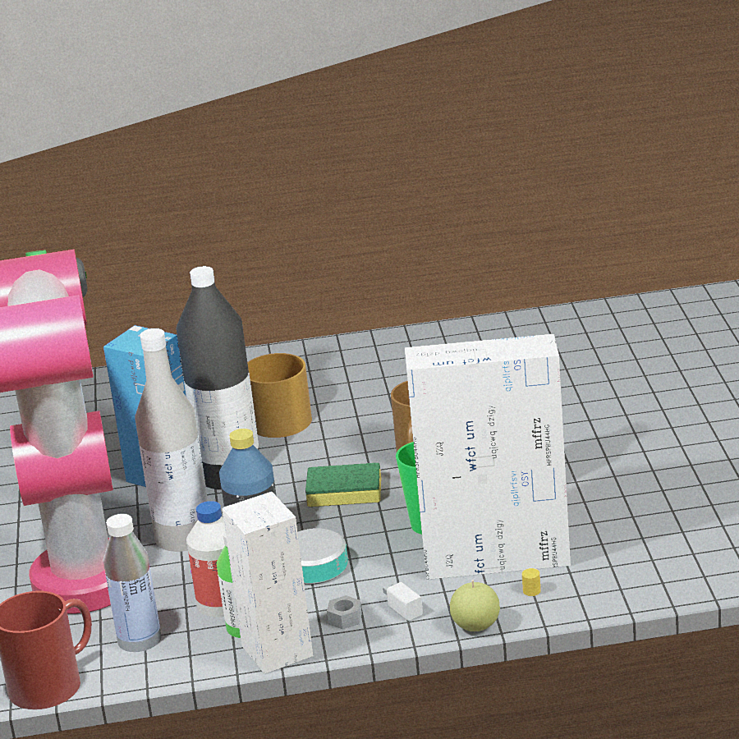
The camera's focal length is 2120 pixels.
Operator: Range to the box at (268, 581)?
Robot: 247 cm
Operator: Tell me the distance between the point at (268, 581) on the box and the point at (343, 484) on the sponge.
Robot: 39 cm
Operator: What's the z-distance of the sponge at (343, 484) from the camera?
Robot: 285 cm
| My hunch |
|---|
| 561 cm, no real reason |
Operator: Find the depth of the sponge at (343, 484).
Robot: 285 cm
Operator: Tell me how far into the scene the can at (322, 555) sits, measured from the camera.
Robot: 268 cm
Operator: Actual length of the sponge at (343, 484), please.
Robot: 10 cm
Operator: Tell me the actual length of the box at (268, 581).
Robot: 21 cm
